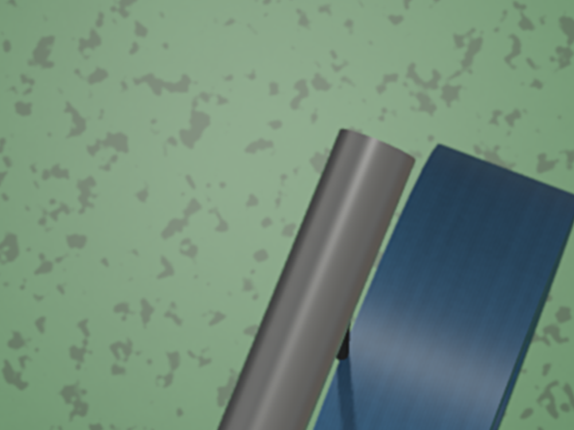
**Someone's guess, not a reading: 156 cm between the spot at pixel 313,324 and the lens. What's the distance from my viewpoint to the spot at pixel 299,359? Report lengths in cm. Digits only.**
34

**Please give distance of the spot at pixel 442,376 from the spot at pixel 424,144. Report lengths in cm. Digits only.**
21.8

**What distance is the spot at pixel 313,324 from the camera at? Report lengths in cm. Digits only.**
34.1

